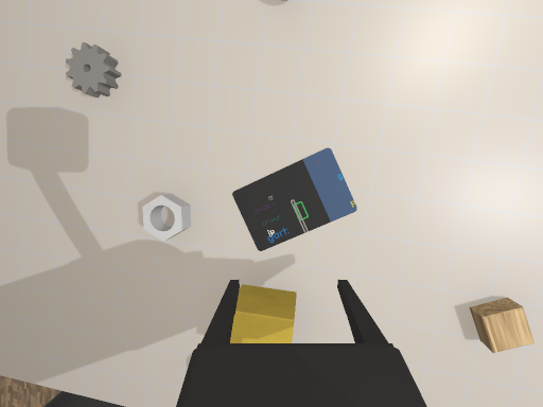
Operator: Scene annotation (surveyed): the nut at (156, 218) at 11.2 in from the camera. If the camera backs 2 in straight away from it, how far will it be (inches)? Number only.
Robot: 13.2
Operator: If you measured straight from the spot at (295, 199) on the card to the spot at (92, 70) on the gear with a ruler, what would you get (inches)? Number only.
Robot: 9.2
